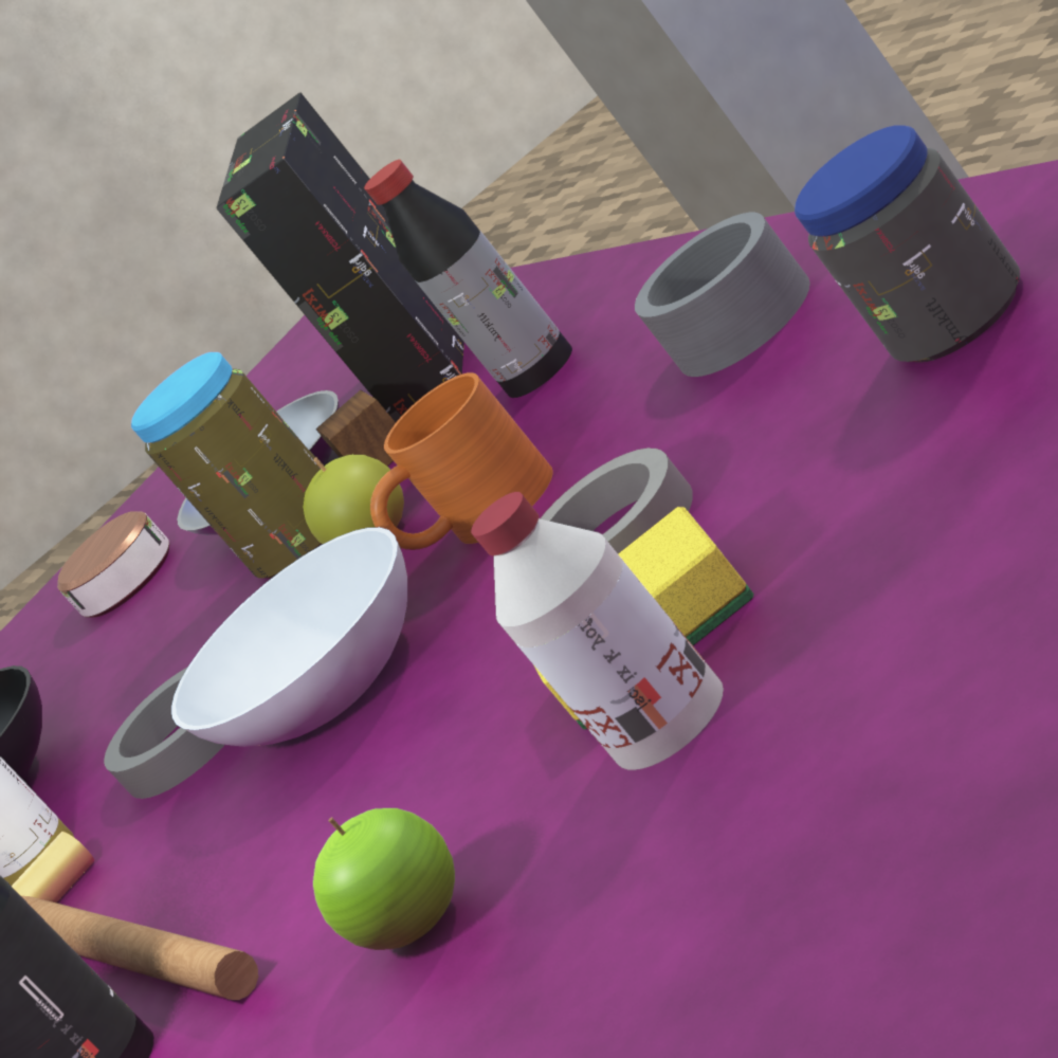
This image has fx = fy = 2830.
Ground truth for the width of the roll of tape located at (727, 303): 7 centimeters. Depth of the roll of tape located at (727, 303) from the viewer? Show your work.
Physical size = 7.0 cm, as given
Edges: (659, 342), (786, 247)
Apparent size = √((786 − 659)² + (342 − 247)²) = 159 px
Depth = focal length × physical size / apparent size = 2830 × 7.0 / 159 = 124.6 cm
